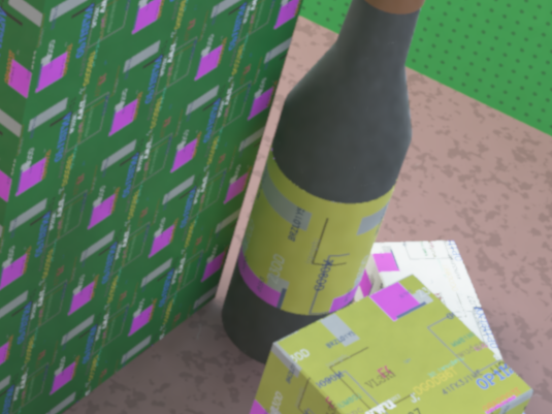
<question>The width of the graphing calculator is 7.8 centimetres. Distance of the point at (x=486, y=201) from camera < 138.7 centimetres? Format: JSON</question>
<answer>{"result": true}</answer>
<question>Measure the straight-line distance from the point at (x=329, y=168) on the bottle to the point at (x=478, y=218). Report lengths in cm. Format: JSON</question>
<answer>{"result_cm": 21.8}</answer>
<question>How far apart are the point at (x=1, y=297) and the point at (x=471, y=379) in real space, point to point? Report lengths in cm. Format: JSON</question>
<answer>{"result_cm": 19.7}</answer>
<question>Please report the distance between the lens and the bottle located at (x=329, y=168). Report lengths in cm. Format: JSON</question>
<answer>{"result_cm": 94.1}</answer>
